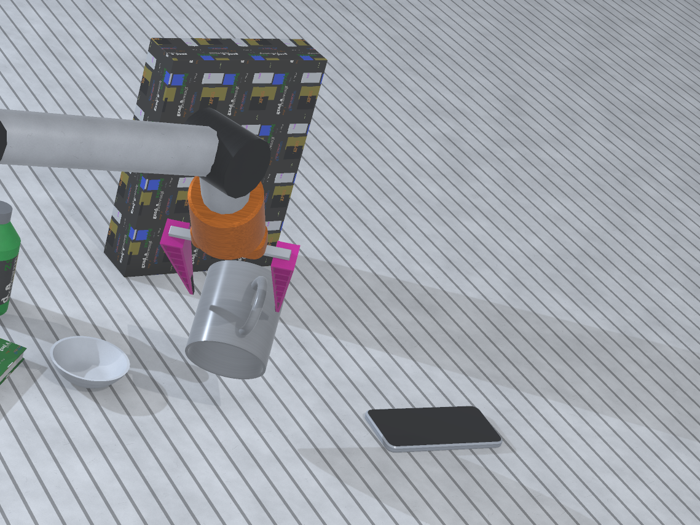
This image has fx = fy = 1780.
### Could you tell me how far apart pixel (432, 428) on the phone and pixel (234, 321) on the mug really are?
around 0.29 meters

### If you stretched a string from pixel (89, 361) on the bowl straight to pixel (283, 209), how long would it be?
around 0.37 meters

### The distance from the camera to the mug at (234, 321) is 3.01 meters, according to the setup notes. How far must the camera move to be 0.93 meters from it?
2.08 meters

